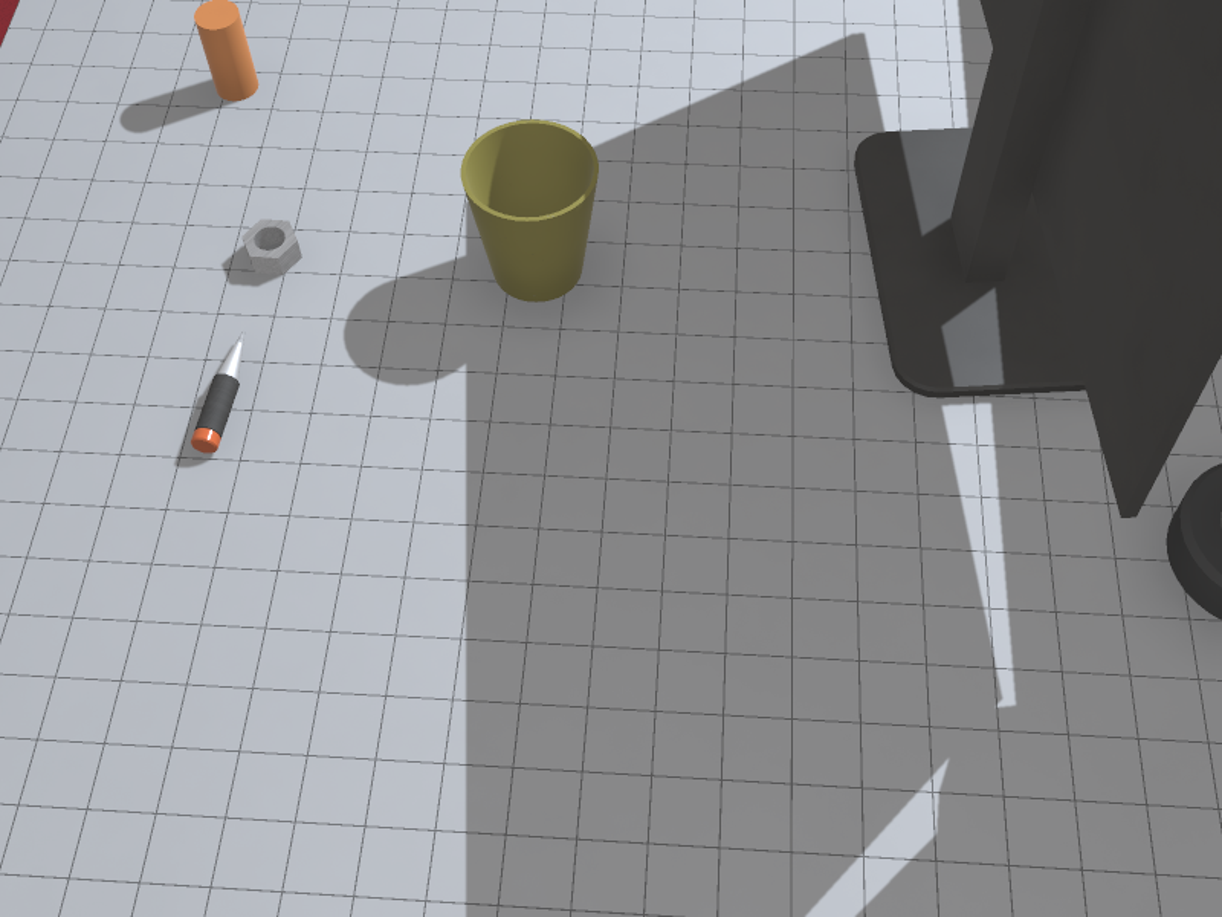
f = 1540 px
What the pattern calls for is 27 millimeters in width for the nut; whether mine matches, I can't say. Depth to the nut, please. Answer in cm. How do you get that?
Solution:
Actual size ≈ 3.1 cm
Edge pixels: (250, 255), (295, 237)
Size in the image = √((295 - 250)² + (255 - 237)²) = 48 px
Depth = focal length · actual size / size in the image = 1540 · 3.1 / 48 = 99.5 cm
